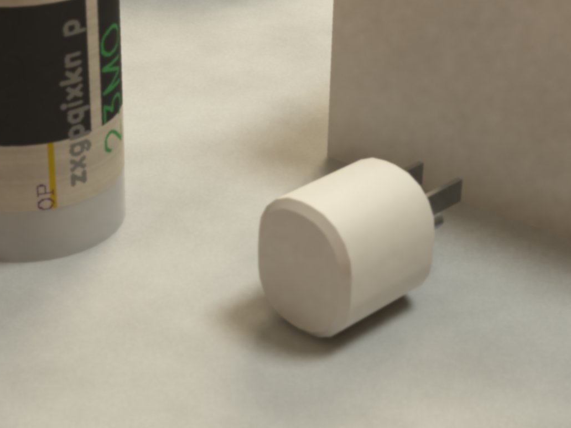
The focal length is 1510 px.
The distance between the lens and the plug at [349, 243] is 34.3 centimetres.
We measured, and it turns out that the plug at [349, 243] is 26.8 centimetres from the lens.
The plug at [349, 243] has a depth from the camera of 26.8 centimetres.
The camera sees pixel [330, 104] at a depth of 34.2 centimetres.
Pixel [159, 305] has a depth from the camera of 29.1 centimetres.
